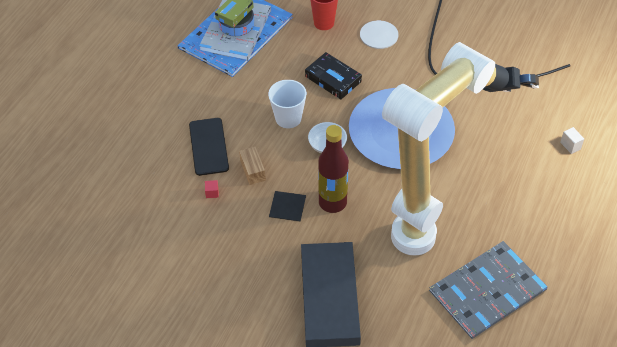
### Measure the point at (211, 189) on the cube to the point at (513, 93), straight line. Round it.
0.7 m

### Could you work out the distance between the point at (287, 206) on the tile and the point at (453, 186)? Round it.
0.4 m

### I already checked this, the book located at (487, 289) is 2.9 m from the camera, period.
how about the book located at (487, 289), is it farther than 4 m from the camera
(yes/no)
no

